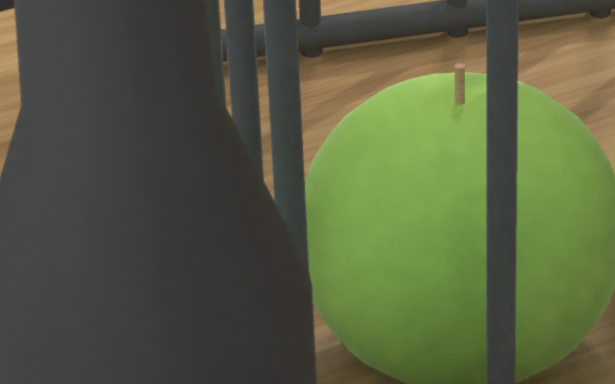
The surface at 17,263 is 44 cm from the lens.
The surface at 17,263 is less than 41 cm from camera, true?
No.
